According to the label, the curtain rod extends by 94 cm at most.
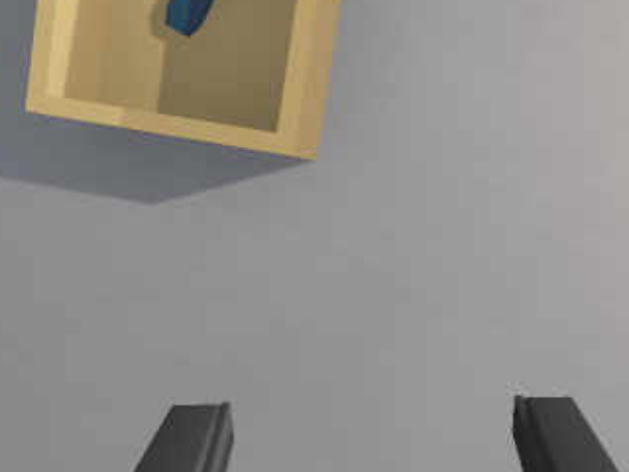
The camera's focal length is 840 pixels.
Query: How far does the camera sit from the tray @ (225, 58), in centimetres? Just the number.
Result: 32.9
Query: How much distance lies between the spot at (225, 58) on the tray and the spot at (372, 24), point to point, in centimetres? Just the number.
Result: 5.8
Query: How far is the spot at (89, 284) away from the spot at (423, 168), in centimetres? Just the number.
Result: 14.3
